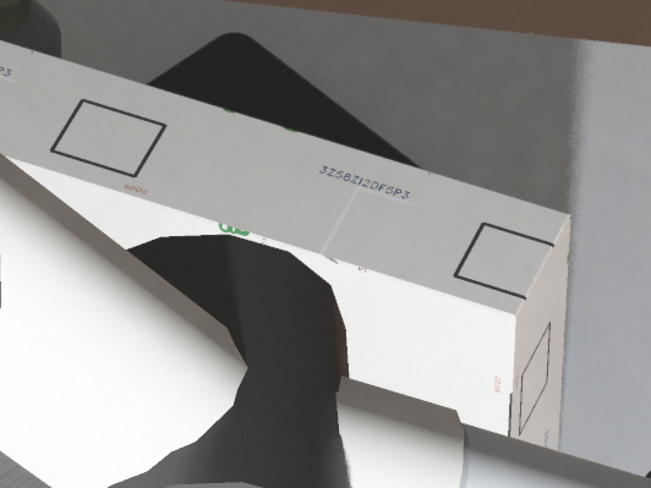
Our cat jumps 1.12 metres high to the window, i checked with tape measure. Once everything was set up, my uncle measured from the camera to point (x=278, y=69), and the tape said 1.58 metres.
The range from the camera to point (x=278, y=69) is 1.58 metres.
